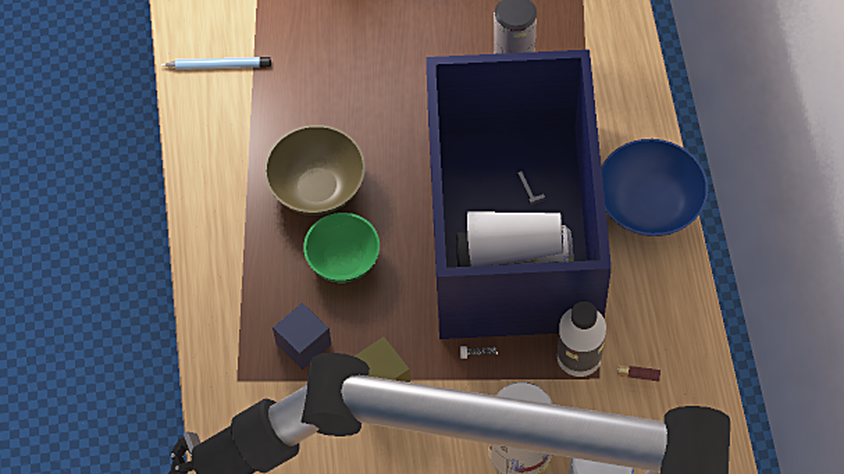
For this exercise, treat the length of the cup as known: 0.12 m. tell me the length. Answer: 0.12 m
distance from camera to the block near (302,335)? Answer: roughly 2.54 m
